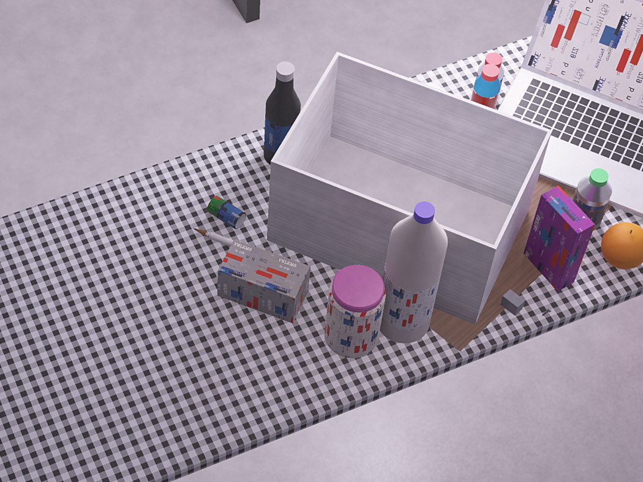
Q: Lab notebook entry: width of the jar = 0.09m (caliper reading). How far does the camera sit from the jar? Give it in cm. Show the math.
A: Real span = 9.0 cm, as given
Opposite edges: (327, 306), (382, 316)
Span in the image = √((382 − 327)² + (316 − 306)²) = 56 px
Focal length ≈ 1480 px
Distance = focal length × real span / span in the image = 1480 × 9.0 / 56 = 237.9 cm
